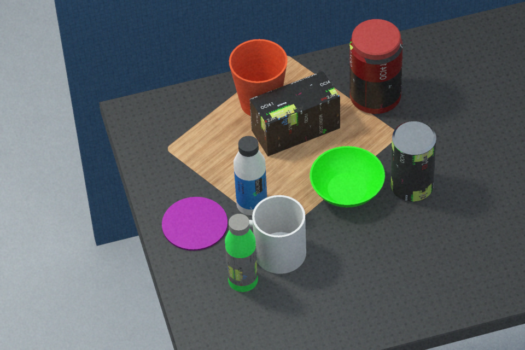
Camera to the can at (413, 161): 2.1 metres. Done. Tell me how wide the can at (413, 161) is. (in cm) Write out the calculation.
Depth = 210.0 cm (from the question)
Endpoints: (391, 160), (434, 162)
Apparent span = √((434 − 391)² + (162 − 160)²) = 43 px
Focal length ≈ 1960 px
Physical span = depth × apparent span ÷ focal length = 210.0 × 43 ÷ 1960 = 4.6 cm
